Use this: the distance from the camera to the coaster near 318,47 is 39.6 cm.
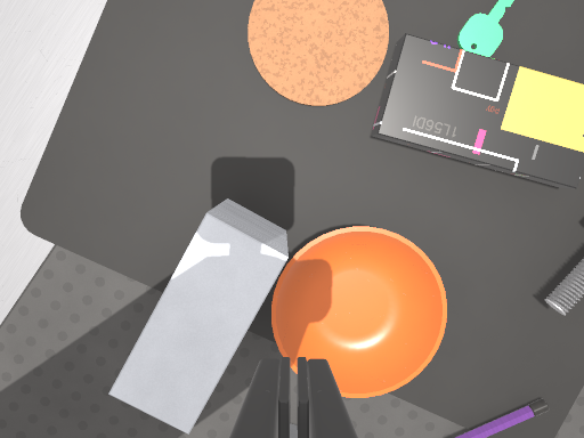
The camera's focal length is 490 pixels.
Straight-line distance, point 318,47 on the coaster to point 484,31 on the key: 13.4 cm.
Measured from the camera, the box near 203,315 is 30 cm away.
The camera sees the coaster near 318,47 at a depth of 39.6 cm.
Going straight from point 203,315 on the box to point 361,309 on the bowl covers 16.7 cm.
